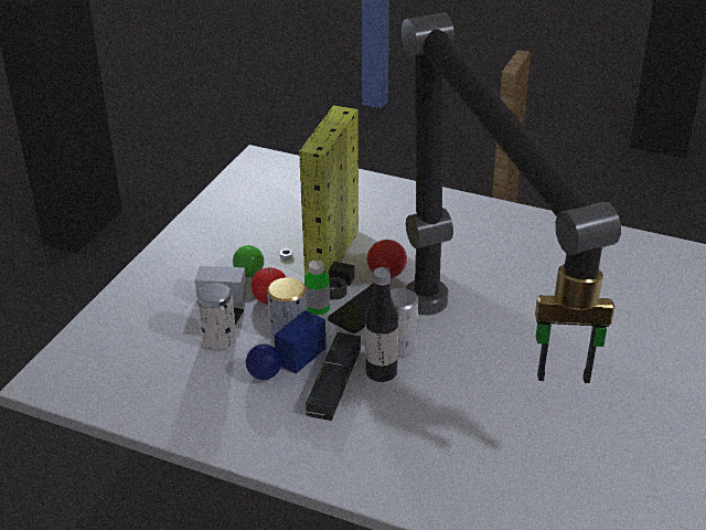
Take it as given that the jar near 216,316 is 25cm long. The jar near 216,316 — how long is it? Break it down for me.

Physical span ≈ 25.0 cm (given)
No estimate is needed, so the answer is 25.0 cm.
